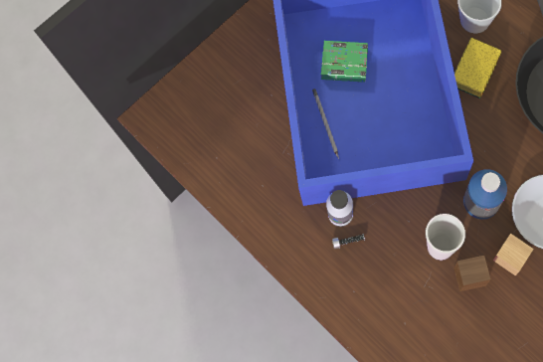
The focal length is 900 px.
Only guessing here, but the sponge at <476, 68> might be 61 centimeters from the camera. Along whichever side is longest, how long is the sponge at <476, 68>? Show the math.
Distance ≈ 169.2 cm
Edges: (464, 92), (486, 45)
Size in the image = sqrt((486 - 464)^2 + (92 - 45)^2) = 52 px
Real size = distance * size in the image / focal length = 169.2 * 52 / 900 = 9.8 cm
